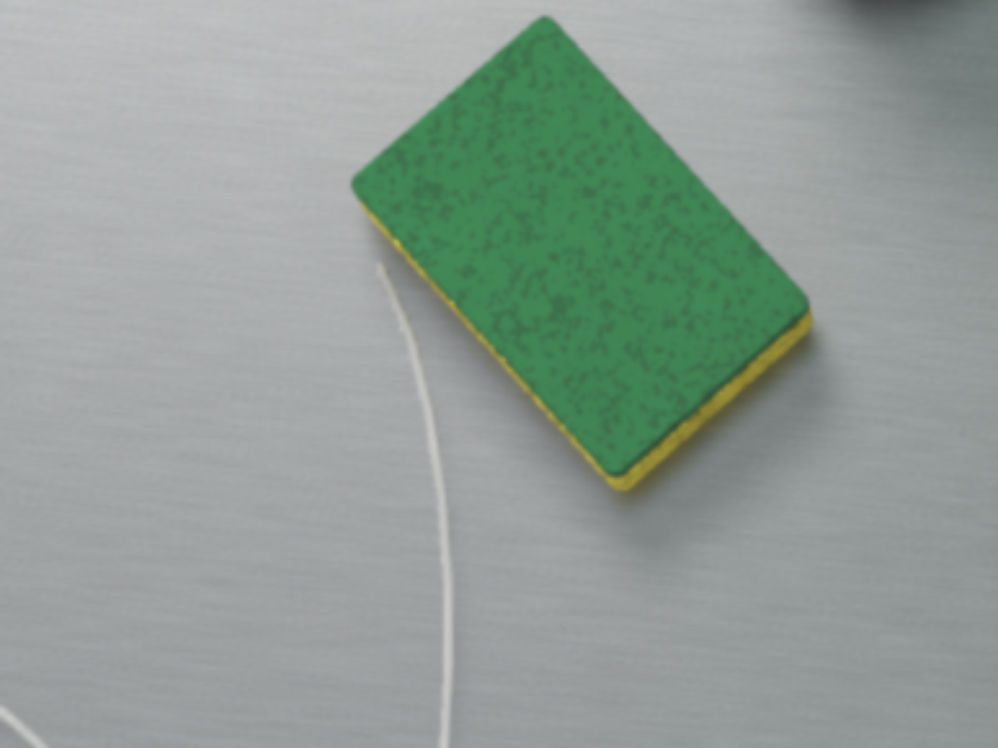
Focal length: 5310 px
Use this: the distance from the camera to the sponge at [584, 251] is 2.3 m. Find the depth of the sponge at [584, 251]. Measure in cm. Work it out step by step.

Distance = 230.0 cm, as given
So the depth is 230.0 cm.
